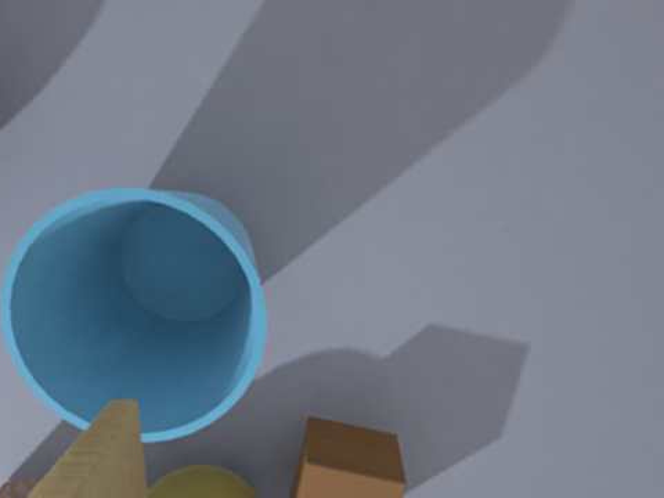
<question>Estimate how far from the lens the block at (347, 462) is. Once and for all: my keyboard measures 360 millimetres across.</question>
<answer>about 265 millimetres</answer>
